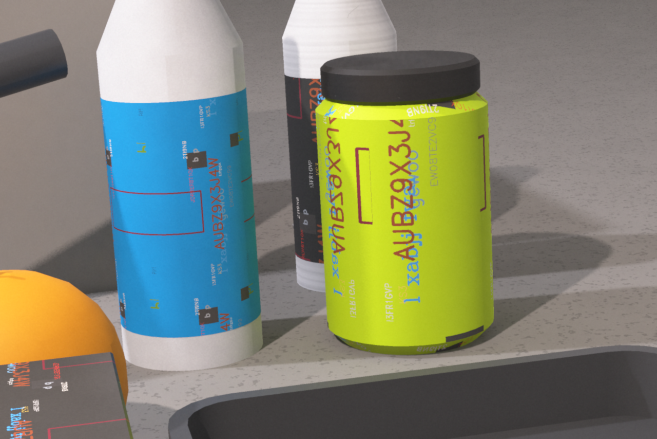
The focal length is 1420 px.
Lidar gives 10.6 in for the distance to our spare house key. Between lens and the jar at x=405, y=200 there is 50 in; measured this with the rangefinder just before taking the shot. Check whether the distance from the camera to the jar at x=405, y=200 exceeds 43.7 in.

Yes.

